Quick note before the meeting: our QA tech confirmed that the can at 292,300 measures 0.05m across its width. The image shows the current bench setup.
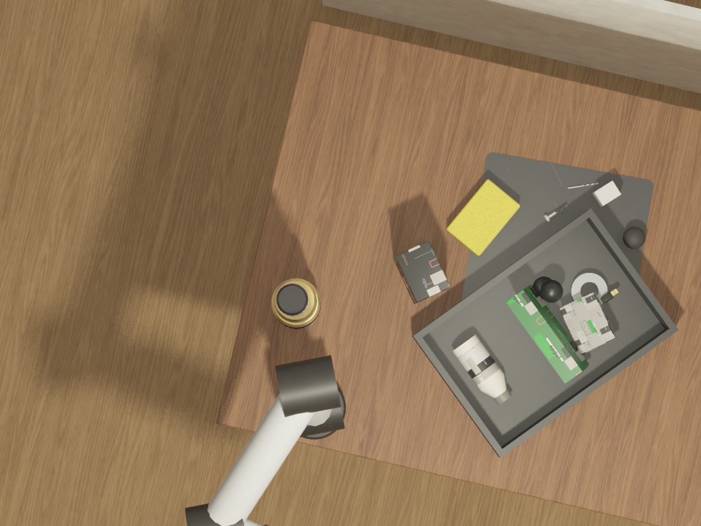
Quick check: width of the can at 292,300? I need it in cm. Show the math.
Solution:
Real span ~ 5.0 cm (your figure)
So the width is 5.0 cm.
